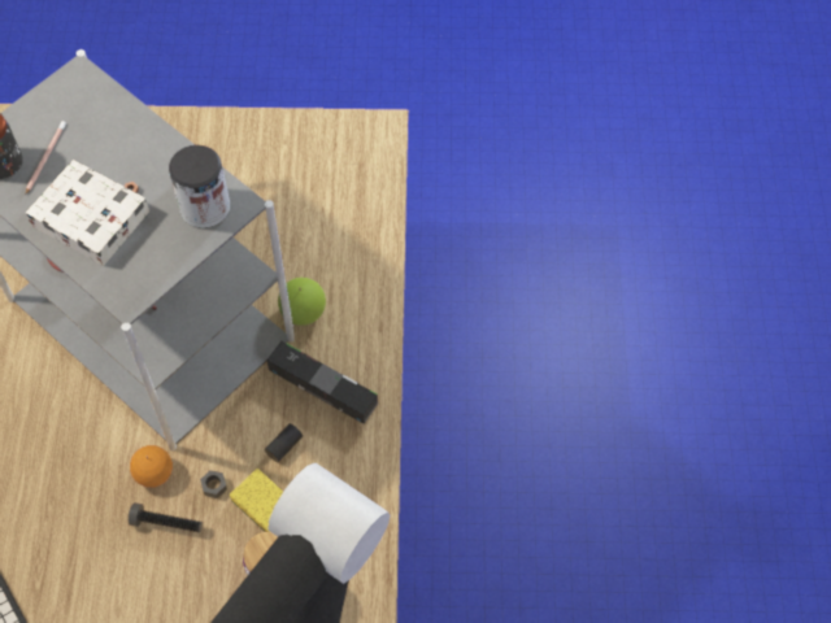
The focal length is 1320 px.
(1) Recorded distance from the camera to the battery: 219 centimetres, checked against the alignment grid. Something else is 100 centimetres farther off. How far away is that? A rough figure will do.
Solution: 319 centimetres.
